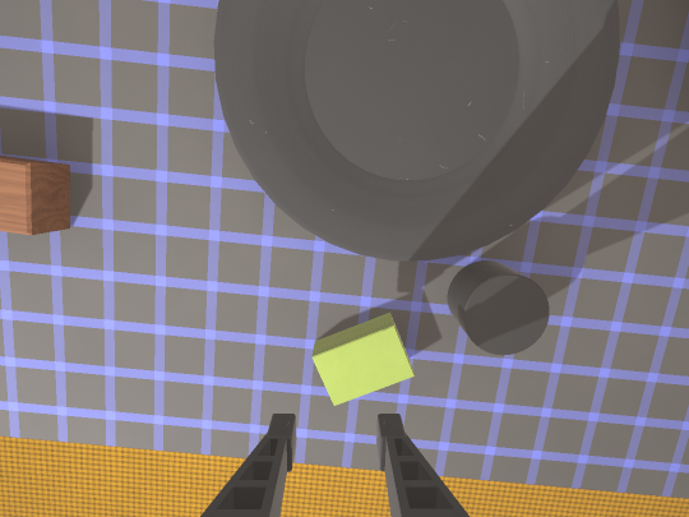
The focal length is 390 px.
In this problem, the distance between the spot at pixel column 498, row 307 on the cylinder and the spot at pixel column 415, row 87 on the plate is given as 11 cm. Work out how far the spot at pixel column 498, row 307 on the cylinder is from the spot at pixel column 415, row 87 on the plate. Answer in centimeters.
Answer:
11
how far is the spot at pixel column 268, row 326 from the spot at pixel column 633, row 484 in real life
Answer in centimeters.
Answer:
24
